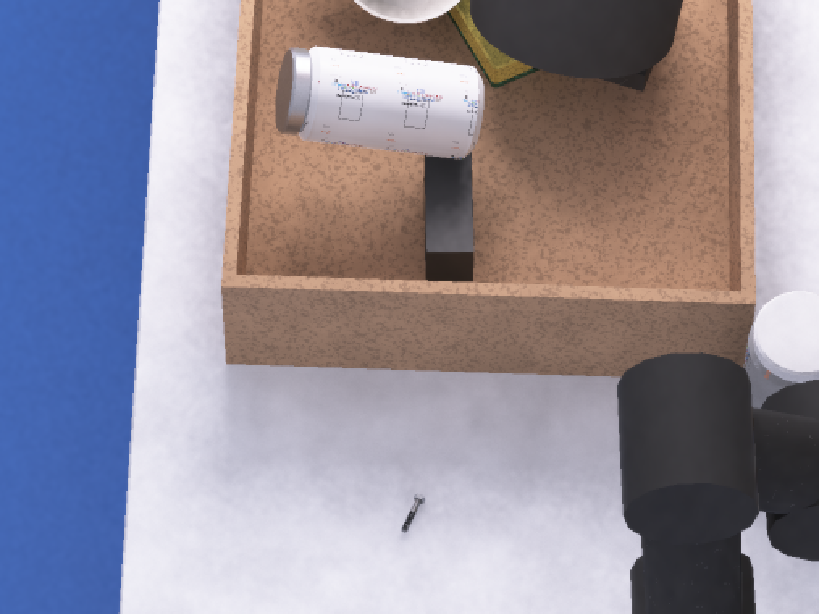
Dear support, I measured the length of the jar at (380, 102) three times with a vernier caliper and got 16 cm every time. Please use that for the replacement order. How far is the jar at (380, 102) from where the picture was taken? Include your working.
True size = 16.0 cm, as given
Edge pixels: (276, 89), (482, 115)
Apparent size = sqrt((482 - 276)^2 + (115 - 89)^2) = 208 px
Focal length ≈ 4170 px
Distance from the camera = focal length * true size / apparent size = 4170 * 16.0 / 208 = 320.8 cm
